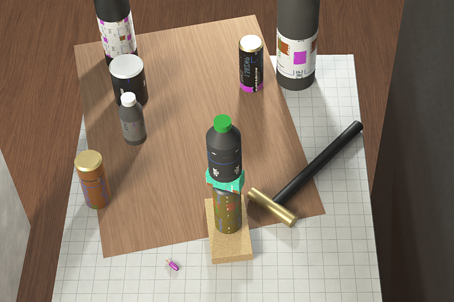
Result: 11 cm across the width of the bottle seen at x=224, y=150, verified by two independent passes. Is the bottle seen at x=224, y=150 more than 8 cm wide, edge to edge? Yes.
